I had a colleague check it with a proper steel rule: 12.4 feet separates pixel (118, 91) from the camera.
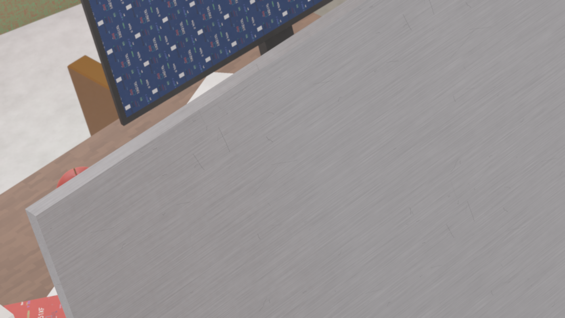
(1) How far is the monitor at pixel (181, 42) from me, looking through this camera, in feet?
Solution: The depth is 12.6 feet.
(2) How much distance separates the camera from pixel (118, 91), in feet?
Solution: The camera is 12.4 feet from pixel (118, 91).
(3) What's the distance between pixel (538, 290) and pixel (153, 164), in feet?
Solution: 3.2 feet
